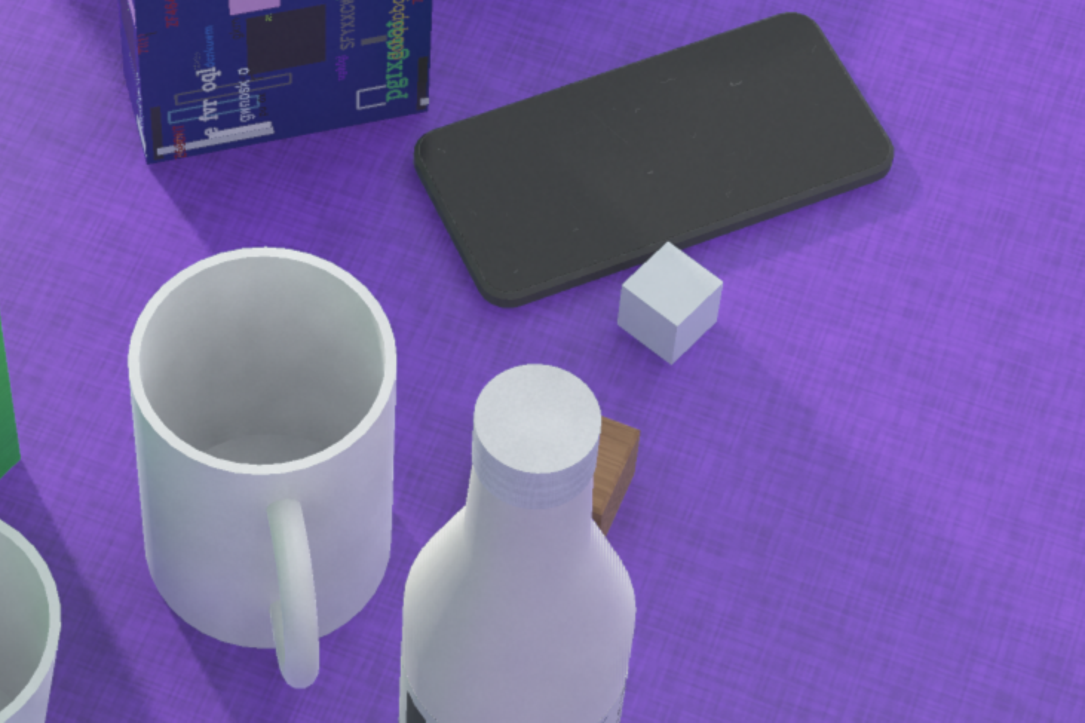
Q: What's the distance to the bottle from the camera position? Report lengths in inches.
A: ~32.6 inches
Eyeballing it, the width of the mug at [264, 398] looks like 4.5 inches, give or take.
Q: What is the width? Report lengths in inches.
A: ~2.9 inches
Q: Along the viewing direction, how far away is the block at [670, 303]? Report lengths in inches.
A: ~41.9 inches
